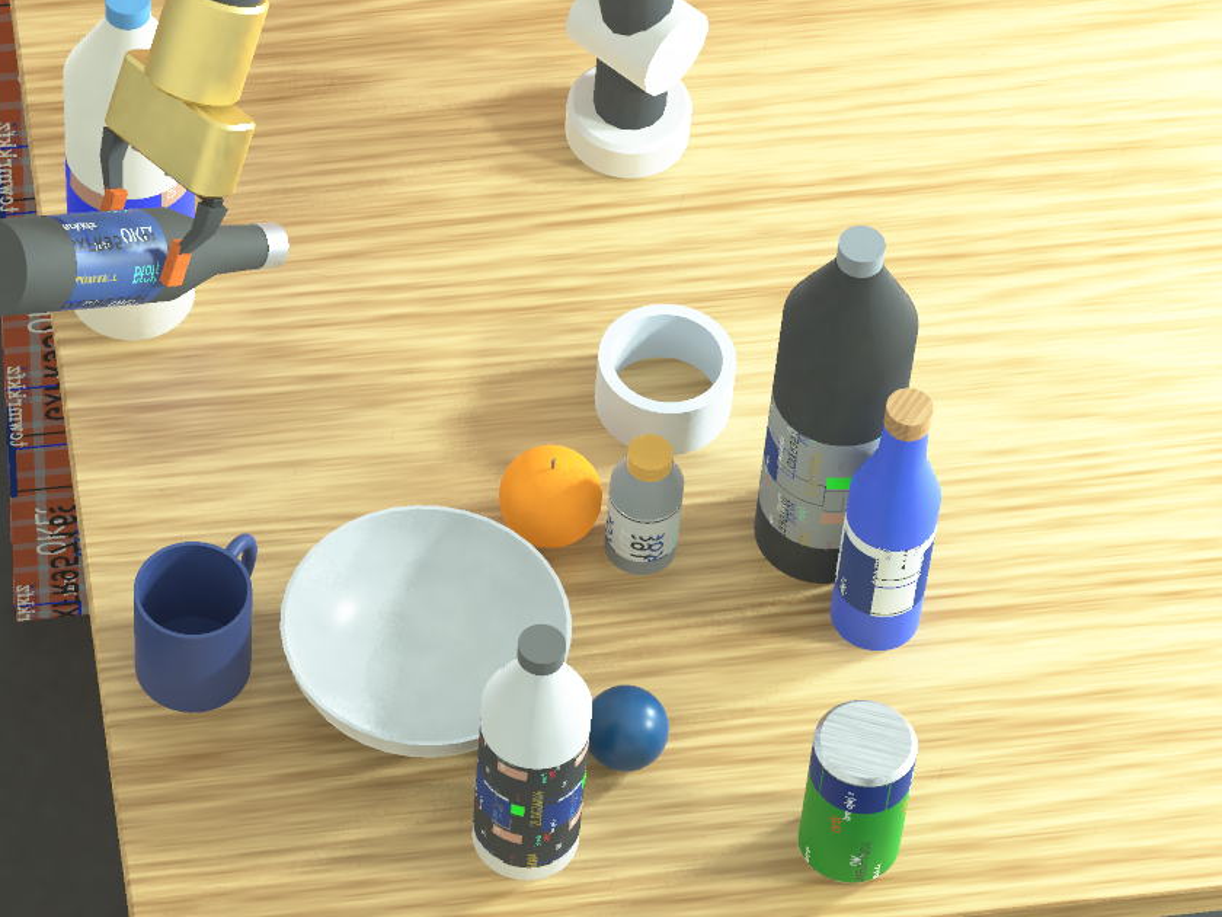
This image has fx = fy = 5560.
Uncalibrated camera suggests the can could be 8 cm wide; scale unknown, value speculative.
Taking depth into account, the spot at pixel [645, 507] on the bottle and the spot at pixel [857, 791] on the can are 28 cm apart.
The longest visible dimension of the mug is 11 cm.
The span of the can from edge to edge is 7 cm.
